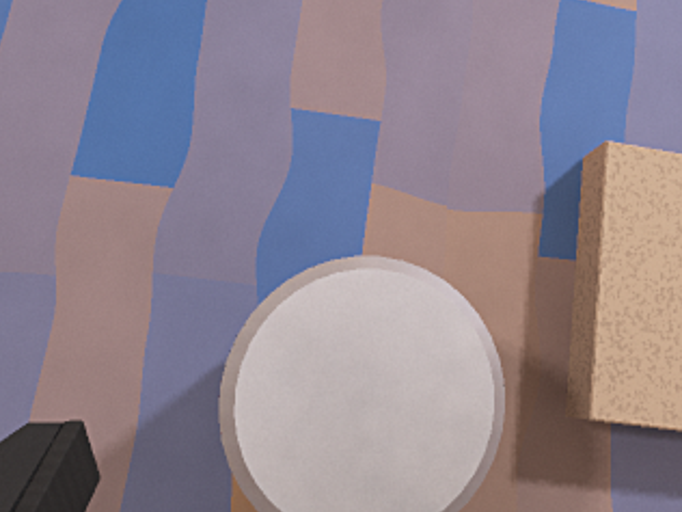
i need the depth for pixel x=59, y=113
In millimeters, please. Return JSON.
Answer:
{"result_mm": 318}
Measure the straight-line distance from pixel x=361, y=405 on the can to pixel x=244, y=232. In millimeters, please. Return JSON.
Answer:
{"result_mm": 132}
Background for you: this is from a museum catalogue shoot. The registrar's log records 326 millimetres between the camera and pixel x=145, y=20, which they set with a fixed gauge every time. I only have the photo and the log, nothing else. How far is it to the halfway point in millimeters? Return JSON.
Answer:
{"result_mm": 163}
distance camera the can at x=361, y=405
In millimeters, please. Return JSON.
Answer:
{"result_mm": 200}
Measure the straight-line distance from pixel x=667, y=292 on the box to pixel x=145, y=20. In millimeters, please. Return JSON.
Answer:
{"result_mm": 242}
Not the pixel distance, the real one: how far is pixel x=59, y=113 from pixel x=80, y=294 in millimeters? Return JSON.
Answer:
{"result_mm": 73}
